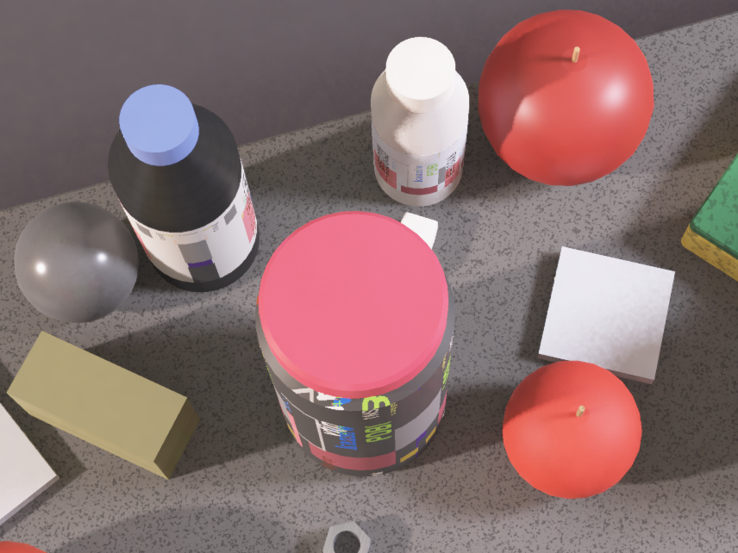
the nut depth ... 64.1 centimetres
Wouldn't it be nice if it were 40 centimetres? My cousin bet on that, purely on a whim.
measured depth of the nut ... 64.1 centimetres
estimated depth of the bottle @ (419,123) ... 62.4 centimetres
